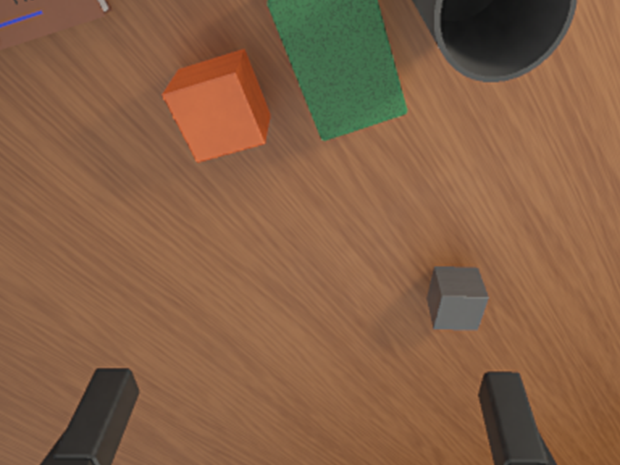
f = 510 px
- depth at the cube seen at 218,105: 35.1 cm.
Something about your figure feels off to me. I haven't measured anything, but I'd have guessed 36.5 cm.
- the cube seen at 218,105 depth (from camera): 35.1 cm.
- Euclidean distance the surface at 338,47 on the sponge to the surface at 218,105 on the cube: 8.7 cm.
